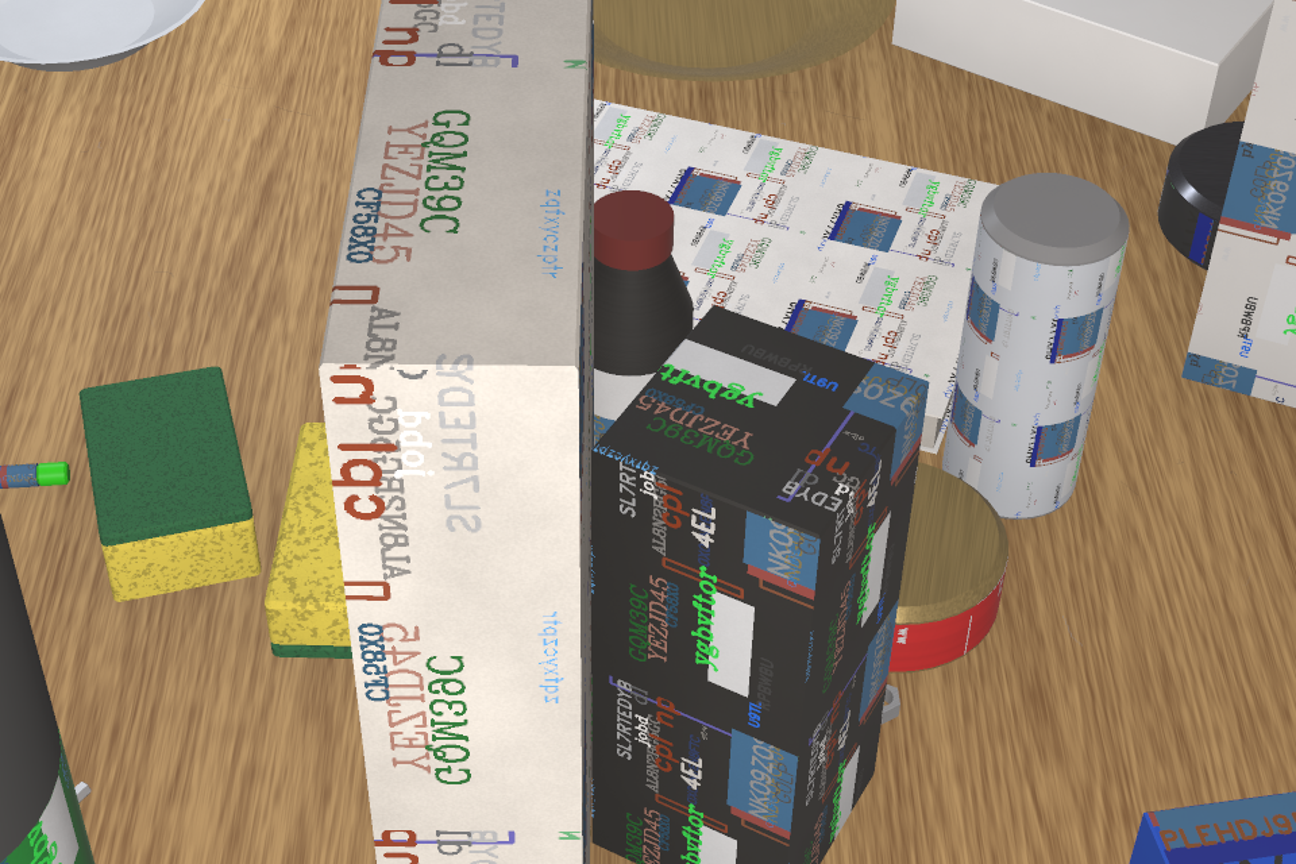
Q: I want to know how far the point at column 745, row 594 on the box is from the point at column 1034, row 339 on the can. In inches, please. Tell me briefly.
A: Just about 8.6 inches.
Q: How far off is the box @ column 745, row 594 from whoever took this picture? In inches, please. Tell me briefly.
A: Estimated at 23.4 inches.
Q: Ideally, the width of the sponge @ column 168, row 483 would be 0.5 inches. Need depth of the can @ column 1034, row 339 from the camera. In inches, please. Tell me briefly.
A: The can @ column 1034, row 339 sits about 30.1 inches away.
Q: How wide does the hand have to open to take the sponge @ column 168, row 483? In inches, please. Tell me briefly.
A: Probably around 2.2 inches.
